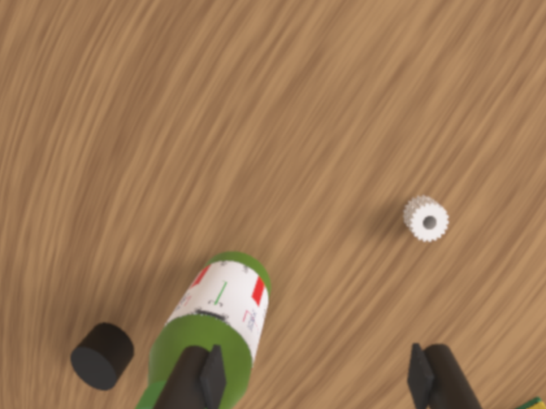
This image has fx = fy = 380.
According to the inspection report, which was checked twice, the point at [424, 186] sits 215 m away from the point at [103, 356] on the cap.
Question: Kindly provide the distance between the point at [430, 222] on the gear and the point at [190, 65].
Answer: The distance is about 152 mm.

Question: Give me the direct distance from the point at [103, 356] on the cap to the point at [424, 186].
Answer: It looks closer to 215 mm, so I'd double-check that 215 m.

